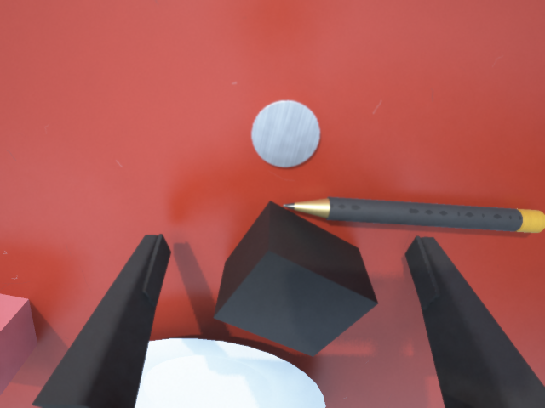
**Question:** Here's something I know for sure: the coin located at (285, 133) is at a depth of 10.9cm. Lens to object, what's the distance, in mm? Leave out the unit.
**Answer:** 109

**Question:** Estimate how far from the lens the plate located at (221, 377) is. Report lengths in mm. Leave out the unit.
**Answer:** 193

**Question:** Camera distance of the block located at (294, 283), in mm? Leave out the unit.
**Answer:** 107

